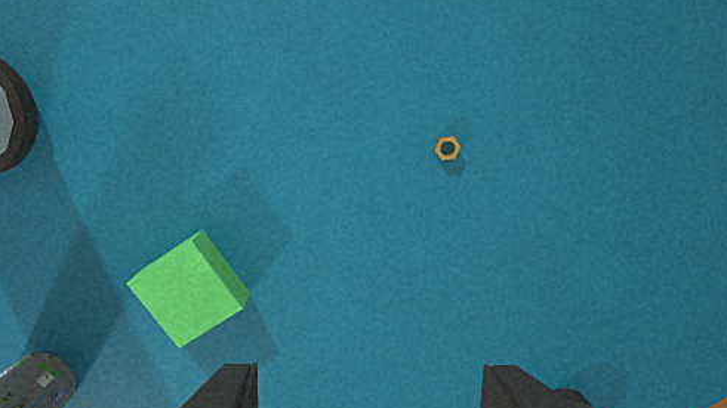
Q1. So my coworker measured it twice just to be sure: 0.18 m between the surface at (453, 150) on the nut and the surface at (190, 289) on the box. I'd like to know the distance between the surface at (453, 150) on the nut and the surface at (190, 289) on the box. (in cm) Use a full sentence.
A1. In the real scene, the surface at (453, 150) on the nut and the surface at (190, 289) on the box are separated by 18 cm, point to point.

